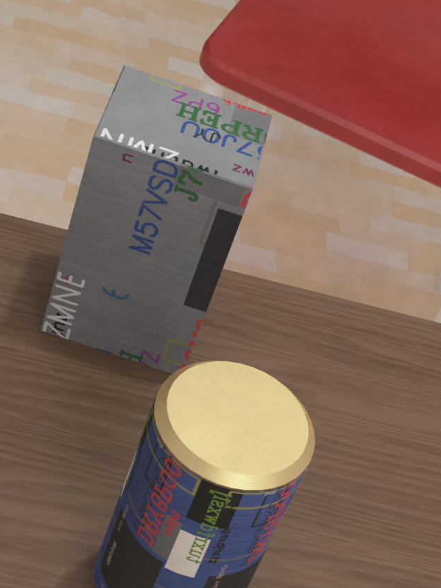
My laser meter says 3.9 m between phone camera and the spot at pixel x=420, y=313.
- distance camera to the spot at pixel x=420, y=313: 3.9 m
